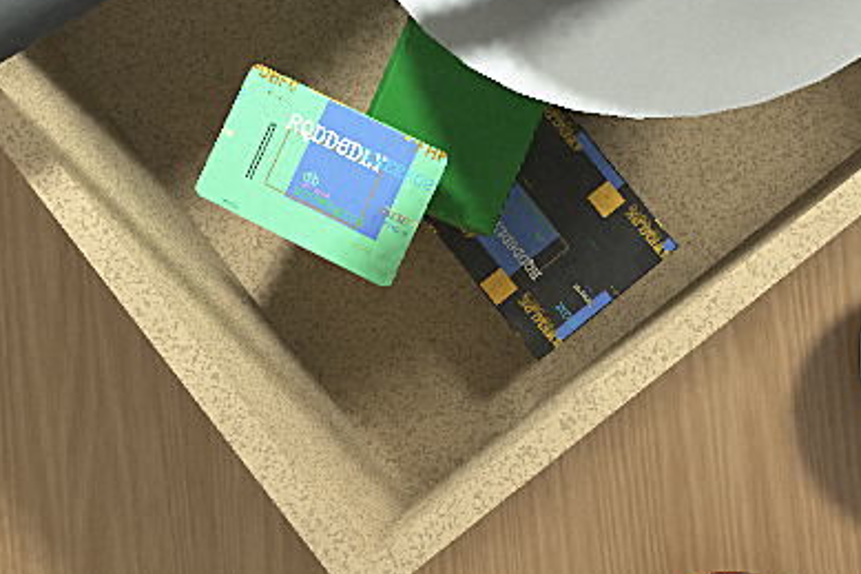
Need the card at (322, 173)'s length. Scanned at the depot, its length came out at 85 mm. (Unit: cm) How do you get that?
Physical size = 8.5 cm, as given
There's nothing to calculate: the length is 8.5 cm.
